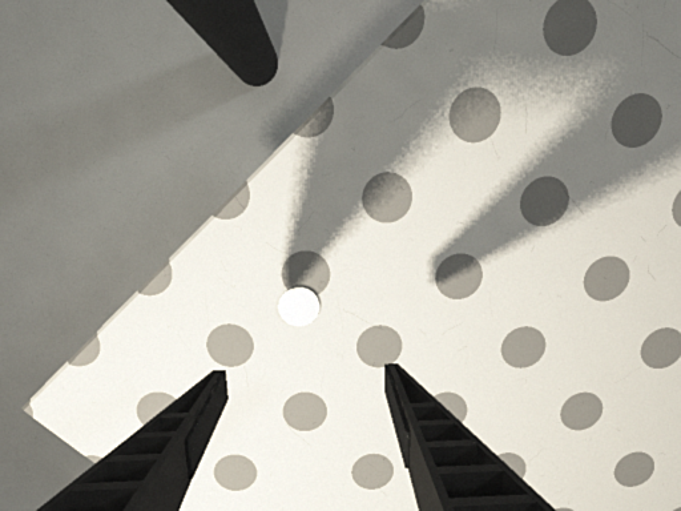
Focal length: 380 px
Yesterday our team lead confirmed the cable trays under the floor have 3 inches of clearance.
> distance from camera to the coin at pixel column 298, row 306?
Approx. 8 inches.
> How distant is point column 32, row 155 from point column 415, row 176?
Approx. 36 inches.
